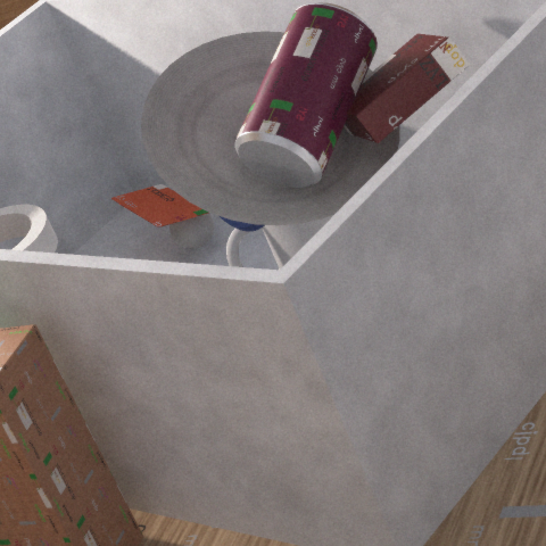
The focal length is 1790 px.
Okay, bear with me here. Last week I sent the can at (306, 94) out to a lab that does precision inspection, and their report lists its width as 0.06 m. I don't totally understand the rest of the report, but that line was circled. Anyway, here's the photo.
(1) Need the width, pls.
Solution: 0.06 m
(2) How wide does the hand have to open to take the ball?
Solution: 0.03 m
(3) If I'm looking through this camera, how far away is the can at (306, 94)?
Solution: 1.2 m
